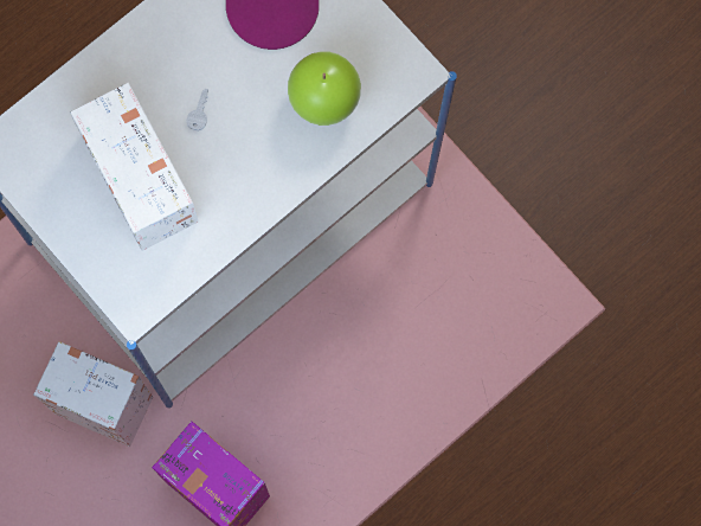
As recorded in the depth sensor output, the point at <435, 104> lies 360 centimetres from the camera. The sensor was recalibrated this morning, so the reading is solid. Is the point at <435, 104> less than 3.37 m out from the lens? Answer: No.
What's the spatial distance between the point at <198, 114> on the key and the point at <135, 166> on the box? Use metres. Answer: 0.13 m
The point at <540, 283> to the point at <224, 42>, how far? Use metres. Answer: 0.65 m
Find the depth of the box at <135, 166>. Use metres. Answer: 1.92 m from the camera.
